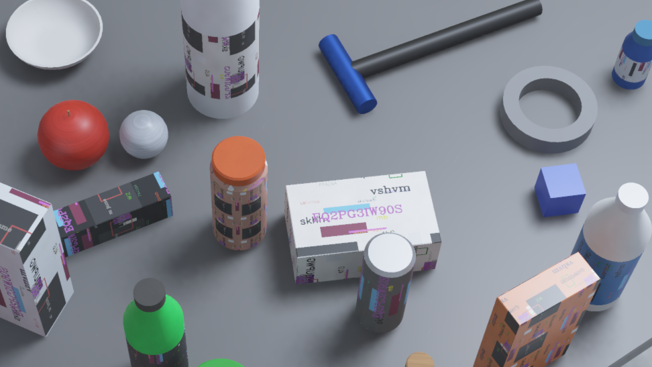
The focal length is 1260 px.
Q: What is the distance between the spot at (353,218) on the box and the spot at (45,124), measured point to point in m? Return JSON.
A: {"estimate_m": 0.37}
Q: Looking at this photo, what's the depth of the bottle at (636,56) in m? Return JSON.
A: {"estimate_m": 1.53}
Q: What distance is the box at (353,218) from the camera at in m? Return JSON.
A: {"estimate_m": 1.39}
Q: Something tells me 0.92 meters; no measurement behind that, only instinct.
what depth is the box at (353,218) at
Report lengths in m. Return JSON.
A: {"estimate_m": 1.39}
